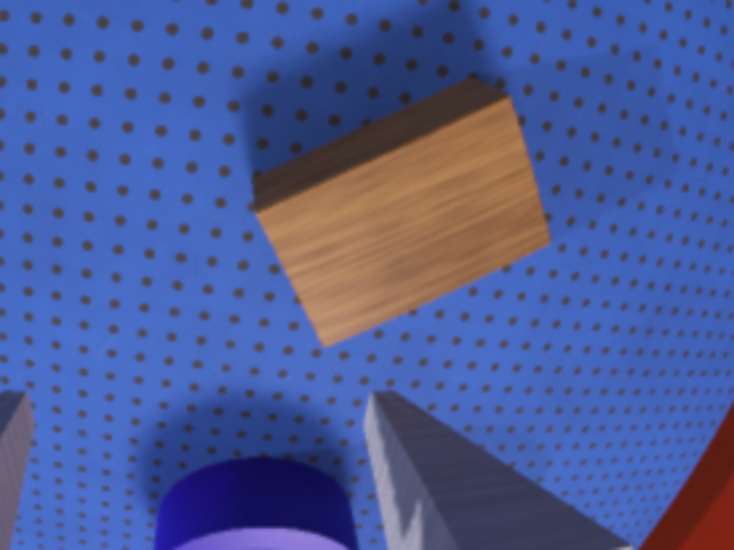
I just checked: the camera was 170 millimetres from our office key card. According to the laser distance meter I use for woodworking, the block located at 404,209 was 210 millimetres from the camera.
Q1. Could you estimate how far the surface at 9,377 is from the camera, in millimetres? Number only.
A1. 250

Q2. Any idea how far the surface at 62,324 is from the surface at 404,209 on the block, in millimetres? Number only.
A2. 155

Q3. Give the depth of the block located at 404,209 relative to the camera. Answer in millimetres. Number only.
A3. 210

